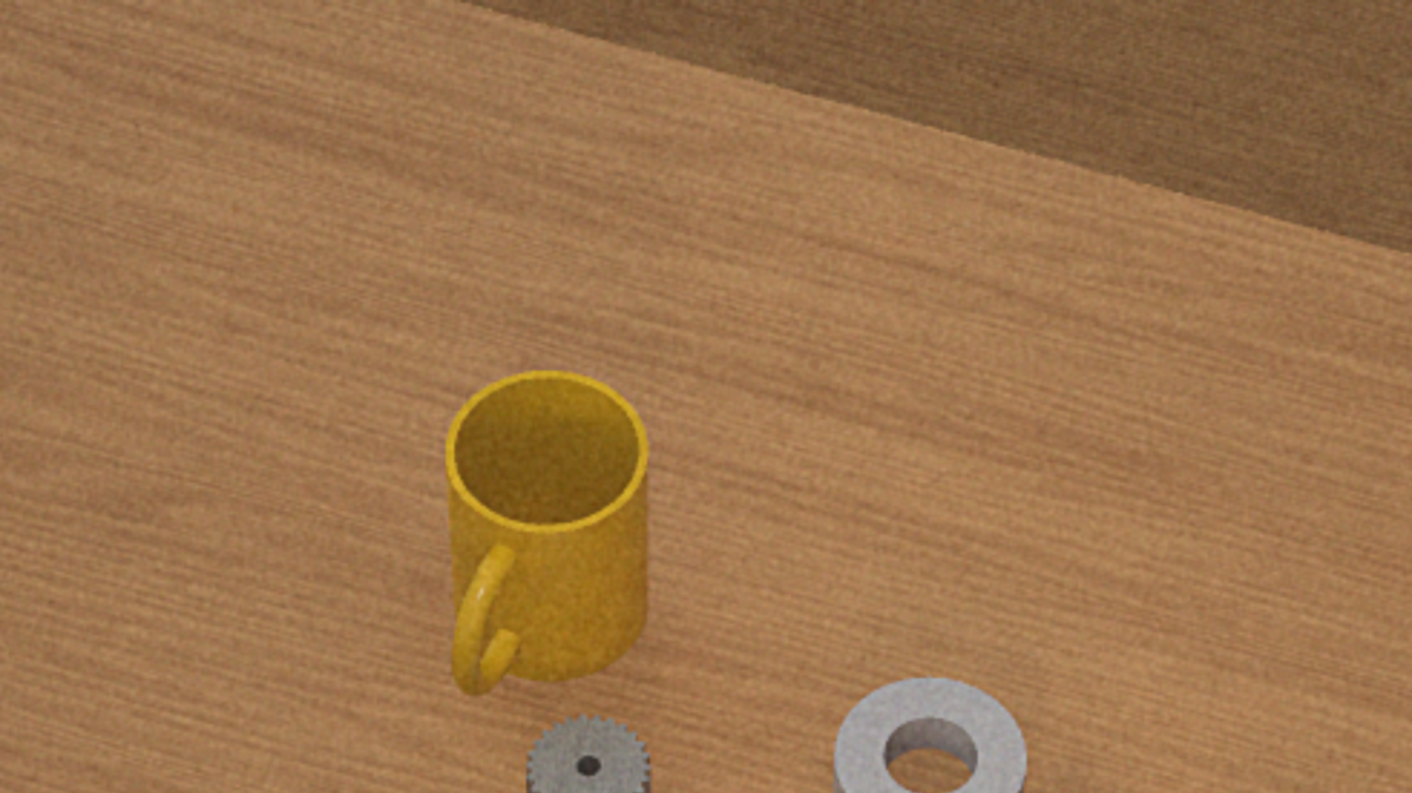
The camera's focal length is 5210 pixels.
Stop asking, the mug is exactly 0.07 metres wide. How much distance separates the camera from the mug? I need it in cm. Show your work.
Actual size = 7.0 cm (as stated)
Edges: (451, 536), (649, 529)
Apparent size = √((649 - 451)² + (536 - 529)²) = 198 px
Distance = focal length × actual size / apparent size = 5210 × 7.0 / 198 = 184.2 cm
